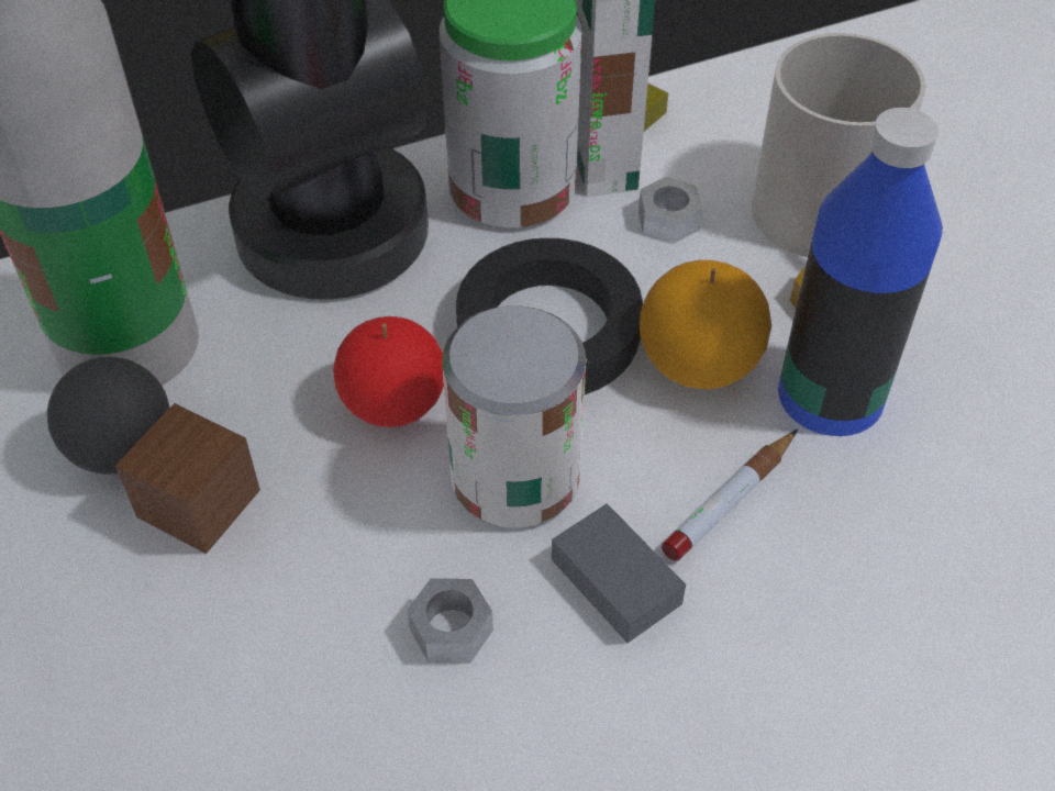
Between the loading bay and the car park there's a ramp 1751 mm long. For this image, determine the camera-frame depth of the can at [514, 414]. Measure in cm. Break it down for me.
True span ≈ 7.1 cm
Edges: (446, 416), (582, 416)
Span in pixels = 582 - 446 = 136 px
Focal length ≈ 1310 px
Depth = focal length × true span / span in pixels = 1310 × 7.1 / 136 = 68.4 cm
